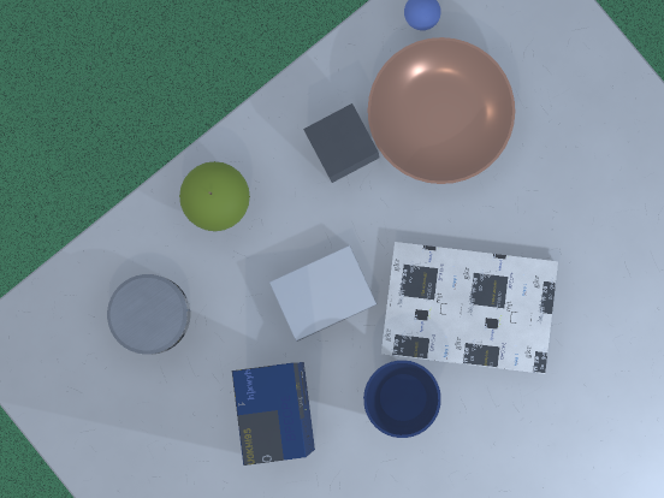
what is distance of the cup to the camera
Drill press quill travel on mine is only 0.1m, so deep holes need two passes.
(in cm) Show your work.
Real size ~ 7.8 cm
Edges: (368, 415), (435, 382)
Size in the image = sqrt((435 - 368)**2 + (415 - 382)**2) = 75 px
Focal length ~ 1860 px
Depth = focal length * real size / size in the image = 1860 * 7.8 / 75 = 193.4 cm
